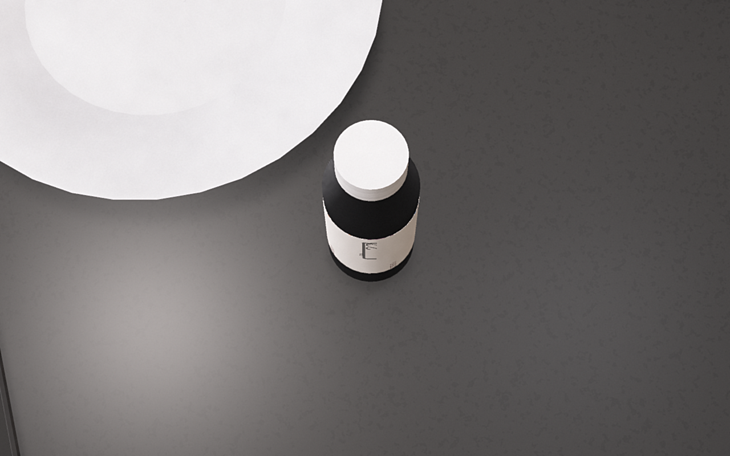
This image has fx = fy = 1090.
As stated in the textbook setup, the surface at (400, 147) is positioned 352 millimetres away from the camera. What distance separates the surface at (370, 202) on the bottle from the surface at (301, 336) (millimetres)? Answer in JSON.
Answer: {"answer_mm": 85}
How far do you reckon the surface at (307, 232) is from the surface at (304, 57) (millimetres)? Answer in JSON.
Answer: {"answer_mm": 74}
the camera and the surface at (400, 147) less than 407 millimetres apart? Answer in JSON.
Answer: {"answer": true}
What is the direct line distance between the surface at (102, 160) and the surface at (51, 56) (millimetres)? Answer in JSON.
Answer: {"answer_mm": 58}
